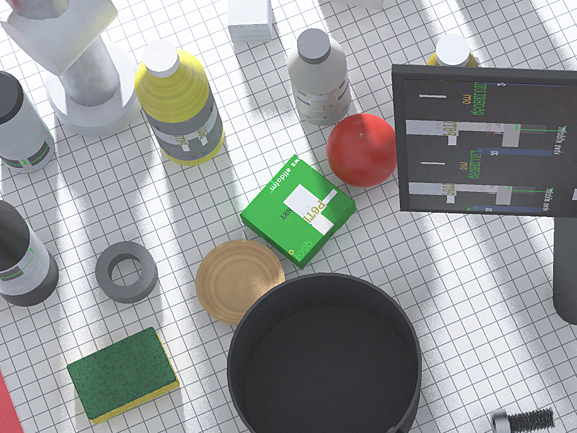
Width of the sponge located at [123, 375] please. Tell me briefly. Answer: Approximately 6 centimetres.
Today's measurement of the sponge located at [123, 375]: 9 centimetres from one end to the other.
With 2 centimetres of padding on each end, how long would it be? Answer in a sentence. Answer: It works out to 13 centimetres.
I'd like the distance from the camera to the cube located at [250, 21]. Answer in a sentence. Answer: It's 162 centimetres away.
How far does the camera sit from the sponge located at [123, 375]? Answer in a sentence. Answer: The depth is 152 centimetres.
